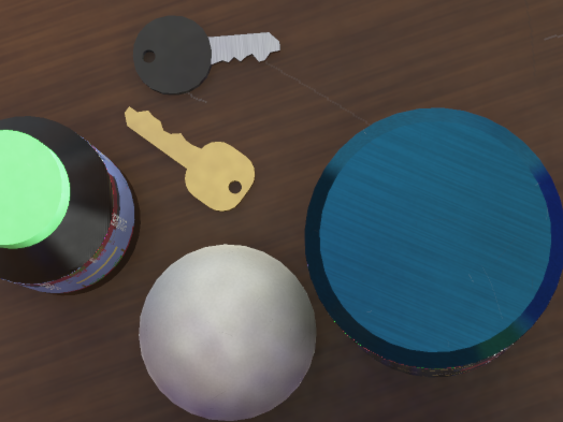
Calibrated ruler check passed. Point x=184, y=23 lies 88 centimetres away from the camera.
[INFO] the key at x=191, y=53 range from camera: 88 centimetres.
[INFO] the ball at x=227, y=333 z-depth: 81 centimetres.
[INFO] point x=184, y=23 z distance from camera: 88 centimetres.
